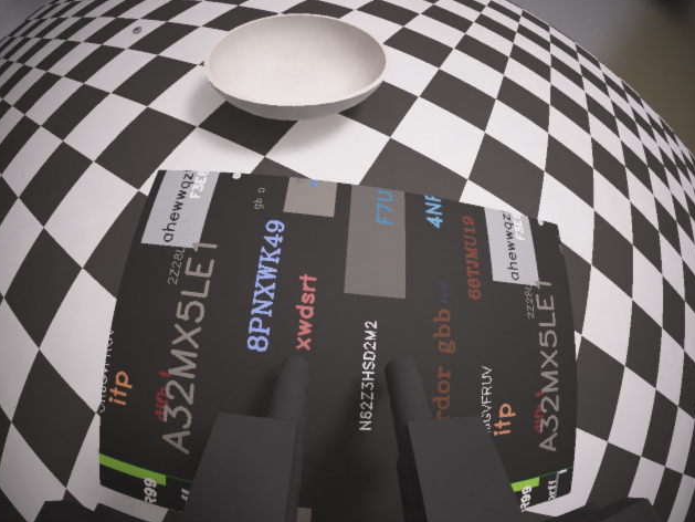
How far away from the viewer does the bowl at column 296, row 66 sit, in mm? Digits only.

209

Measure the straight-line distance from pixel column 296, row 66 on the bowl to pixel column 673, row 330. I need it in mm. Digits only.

407

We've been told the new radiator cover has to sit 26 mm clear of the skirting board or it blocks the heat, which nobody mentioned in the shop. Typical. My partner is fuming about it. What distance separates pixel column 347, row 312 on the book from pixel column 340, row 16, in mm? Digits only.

302

